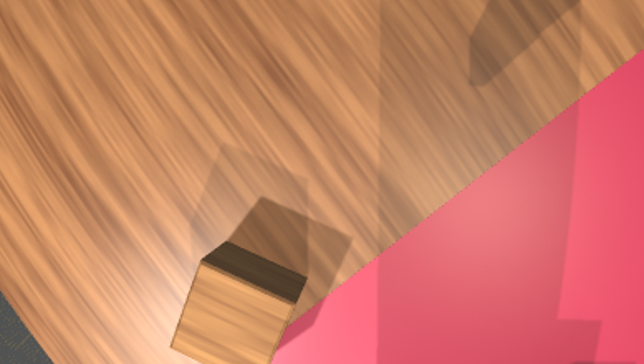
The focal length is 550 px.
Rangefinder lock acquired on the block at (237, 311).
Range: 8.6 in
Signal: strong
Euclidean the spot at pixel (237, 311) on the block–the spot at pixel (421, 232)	3.6 in
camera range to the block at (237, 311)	8.6 in
